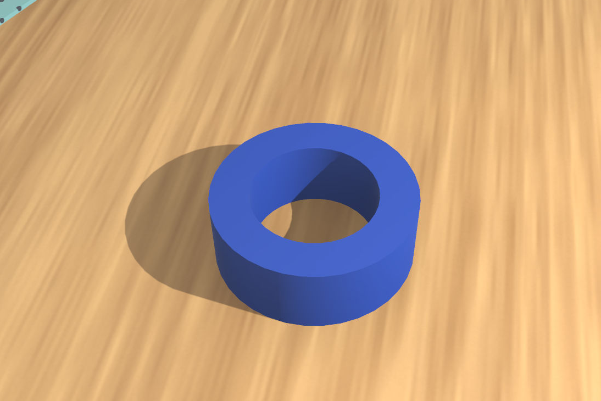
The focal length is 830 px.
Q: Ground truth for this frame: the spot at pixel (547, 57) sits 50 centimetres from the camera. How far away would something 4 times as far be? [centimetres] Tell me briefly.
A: It works out to 200 centimetres.
